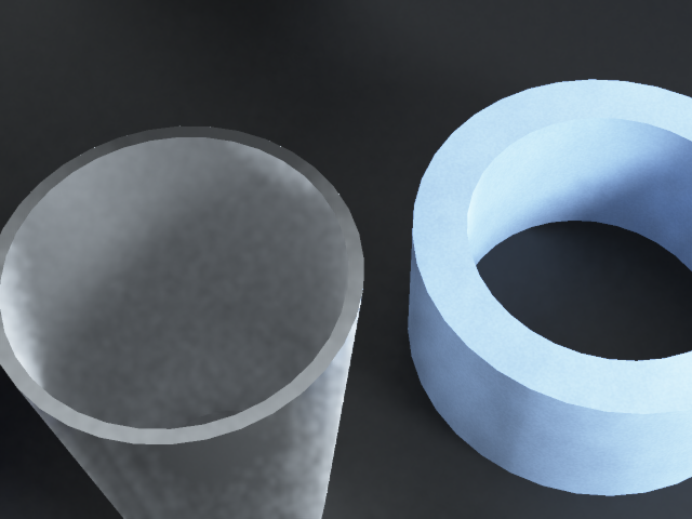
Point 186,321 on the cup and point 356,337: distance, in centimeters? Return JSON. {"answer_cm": 6.6}
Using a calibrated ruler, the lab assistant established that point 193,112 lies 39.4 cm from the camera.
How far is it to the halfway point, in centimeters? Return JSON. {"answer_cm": 19.7}
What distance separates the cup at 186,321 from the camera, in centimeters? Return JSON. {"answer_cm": 29.5}
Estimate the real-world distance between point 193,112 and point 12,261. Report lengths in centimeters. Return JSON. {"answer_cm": 16.7}
